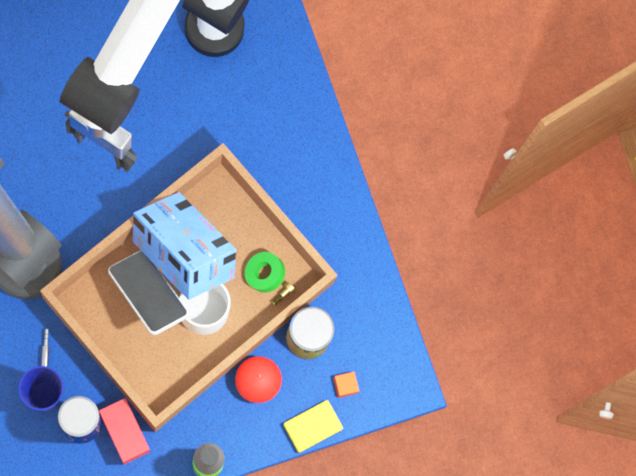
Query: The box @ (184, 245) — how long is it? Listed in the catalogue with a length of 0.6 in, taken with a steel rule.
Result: 0.6 in can't be right. It looks like about 0.6 feet.
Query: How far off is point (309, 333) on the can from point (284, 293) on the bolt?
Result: 0.4 feet
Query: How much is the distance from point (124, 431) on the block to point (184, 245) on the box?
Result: 1.1 feet
